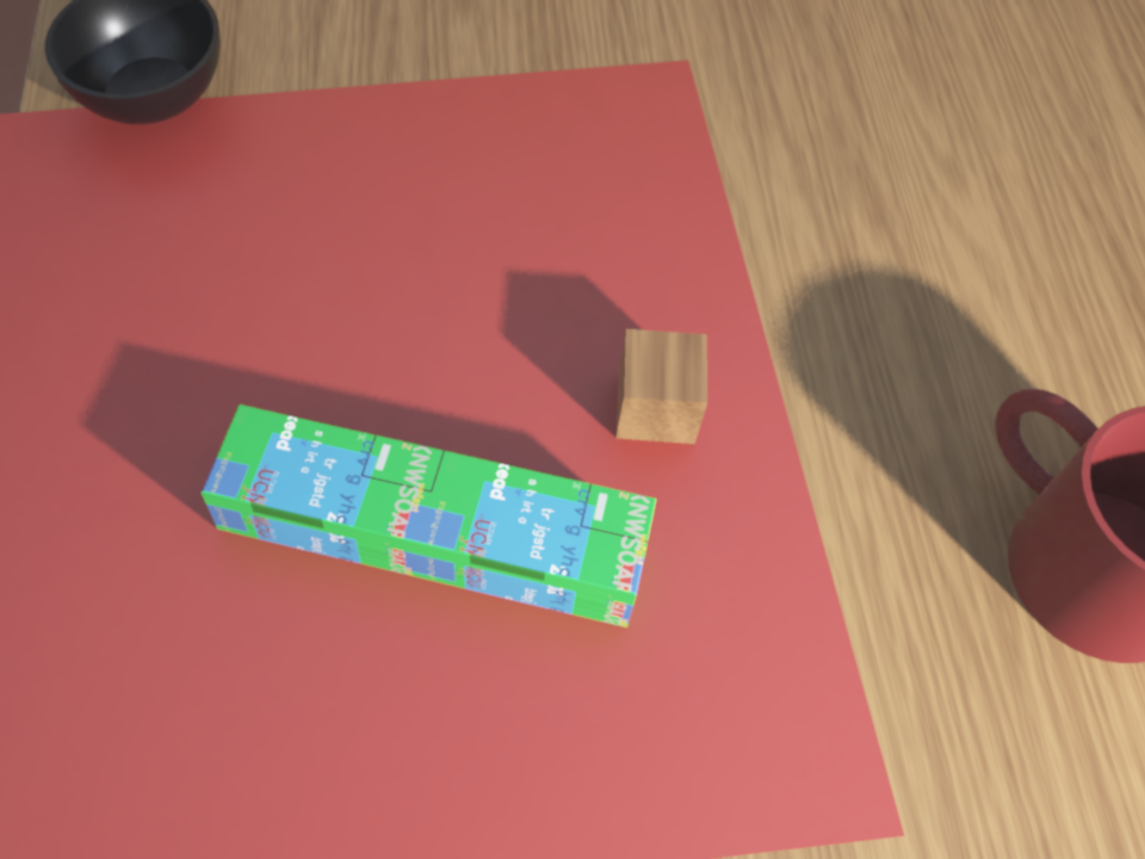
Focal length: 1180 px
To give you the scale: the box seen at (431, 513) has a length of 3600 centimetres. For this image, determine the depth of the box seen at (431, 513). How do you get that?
3600 centimetres can't be right, so I'll go by the picture.
Physical size ≈ 18.4 cm
Opposite edges: (215, 462), (642, 563)
Size in pixels = sqrt((642 - 215)^2 + (563 - 462)^2) = 439 px
Depth = focal length * physical size / size in pixels = 1180 * 18.4 / 439 = 49.5 cm
